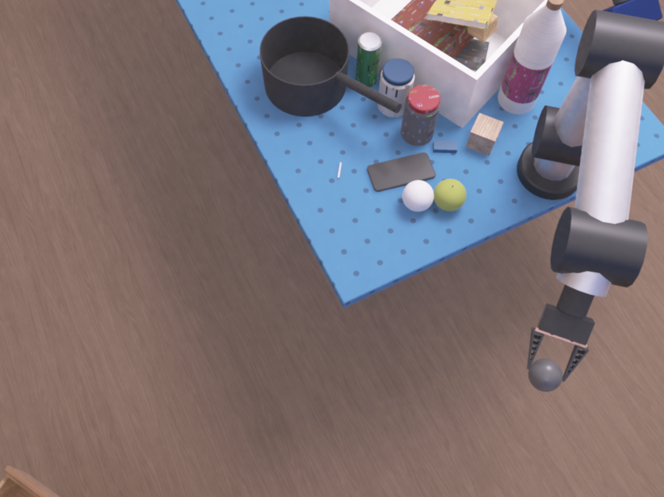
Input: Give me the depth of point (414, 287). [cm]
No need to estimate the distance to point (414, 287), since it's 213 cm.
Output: 213
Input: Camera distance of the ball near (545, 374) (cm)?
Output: 117.5
